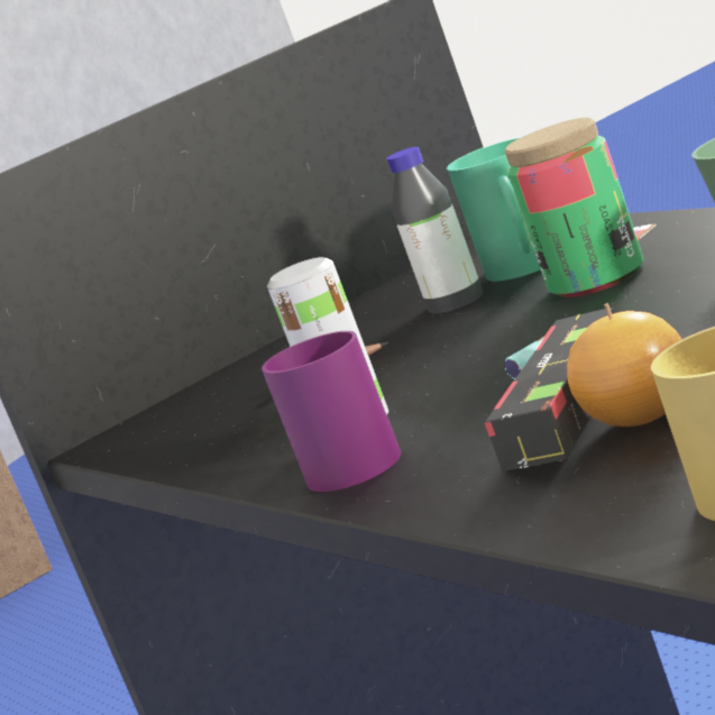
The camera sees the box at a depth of 1.139 m.
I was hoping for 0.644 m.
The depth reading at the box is 1.139 m.
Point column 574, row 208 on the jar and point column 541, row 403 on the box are 0.36 m apart.
